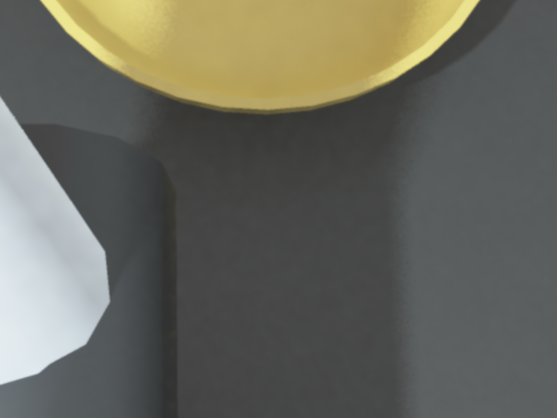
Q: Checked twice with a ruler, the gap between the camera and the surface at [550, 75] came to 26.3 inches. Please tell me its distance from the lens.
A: 26.3 inches
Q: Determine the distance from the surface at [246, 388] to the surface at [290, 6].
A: 4.2 inches
